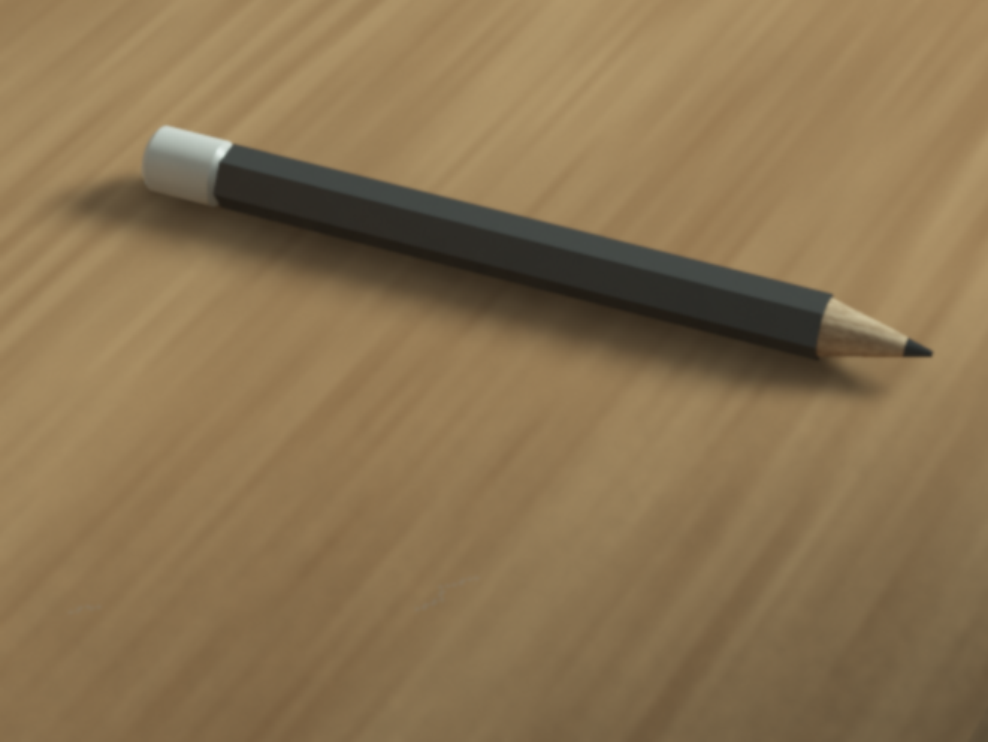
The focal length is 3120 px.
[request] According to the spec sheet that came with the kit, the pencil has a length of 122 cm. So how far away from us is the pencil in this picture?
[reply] 457 millimetres
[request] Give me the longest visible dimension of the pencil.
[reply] That 122 cm doesn't fit this picture. I'd estimate 122 millimetres.
